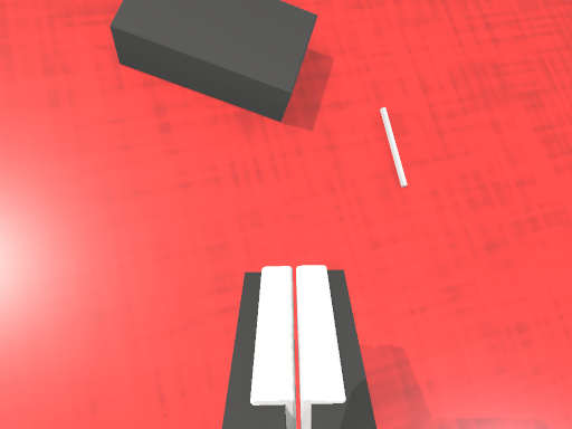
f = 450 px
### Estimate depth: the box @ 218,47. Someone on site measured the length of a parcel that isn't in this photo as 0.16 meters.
0.19 meters

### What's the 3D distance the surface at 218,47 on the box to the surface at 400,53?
0.105 meters

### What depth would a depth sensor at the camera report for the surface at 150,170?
0.198 meters

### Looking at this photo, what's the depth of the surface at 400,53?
0.242 meters

